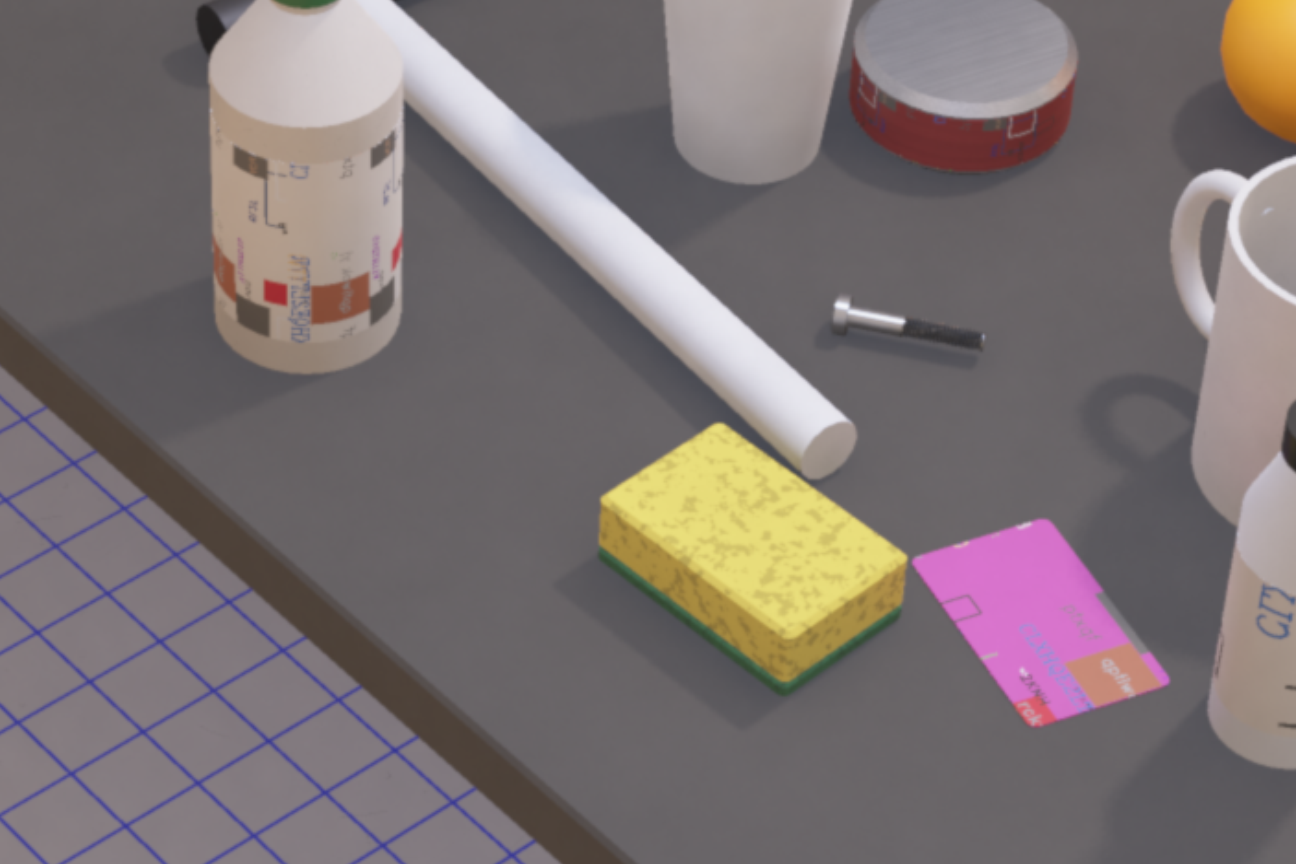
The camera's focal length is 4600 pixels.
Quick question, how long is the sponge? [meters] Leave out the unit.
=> 0.1
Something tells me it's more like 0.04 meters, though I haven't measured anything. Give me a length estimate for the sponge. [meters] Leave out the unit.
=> 0.1
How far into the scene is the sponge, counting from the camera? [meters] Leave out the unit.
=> 1.54
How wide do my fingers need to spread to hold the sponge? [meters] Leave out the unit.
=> 0.06
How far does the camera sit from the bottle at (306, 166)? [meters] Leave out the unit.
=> 1.59
